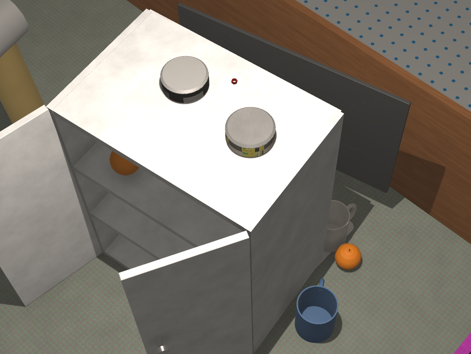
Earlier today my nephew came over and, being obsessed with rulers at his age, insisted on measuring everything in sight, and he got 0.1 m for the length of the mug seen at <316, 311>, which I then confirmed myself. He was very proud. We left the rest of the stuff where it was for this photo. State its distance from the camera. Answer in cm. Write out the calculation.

Real span ≈ 10.0 cm (from the question)
Edge pixels: (313, 342), (319, 281)
Apparent span = √((319 - 313)² + (342 - 281)²) = 61 px
Focal length ≈ 800 px
Distance from the camera = focal length · real span / apparent span = 800 · 10.0 / 61 = 131.1 cm
